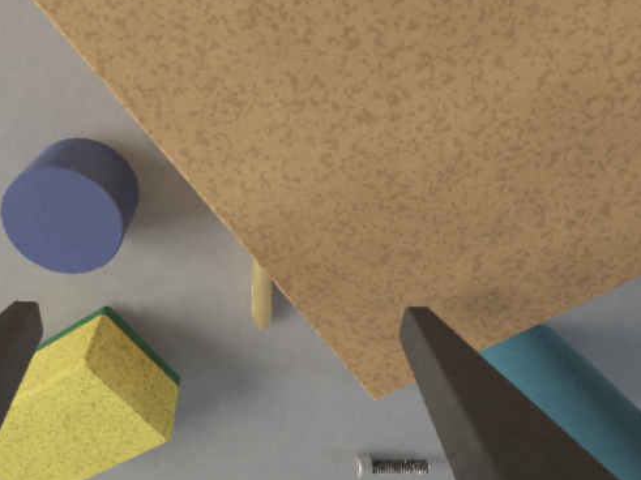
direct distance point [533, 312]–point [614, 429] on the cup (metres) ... 0.089
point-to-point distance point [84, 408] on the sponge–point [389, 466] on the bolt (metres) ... 0.185
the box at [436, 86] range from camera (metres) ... 0.122
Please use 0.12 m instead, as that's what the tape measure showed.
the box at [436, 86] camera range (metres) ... 0.12
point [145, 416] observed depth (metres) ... 0.228
